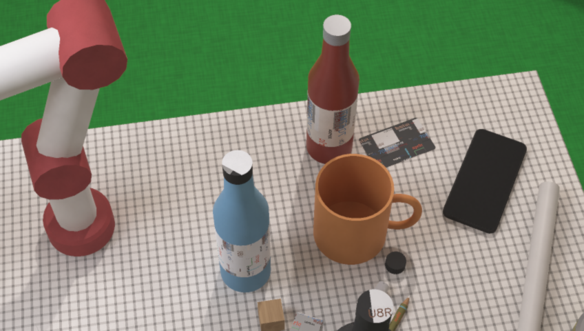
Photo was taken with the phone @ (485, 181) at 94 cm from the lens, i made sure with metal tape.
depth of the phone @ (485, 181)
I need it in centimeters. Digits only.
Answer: 94
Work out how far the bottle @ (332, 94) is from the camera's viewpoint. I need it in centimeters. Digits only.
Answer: 86.4
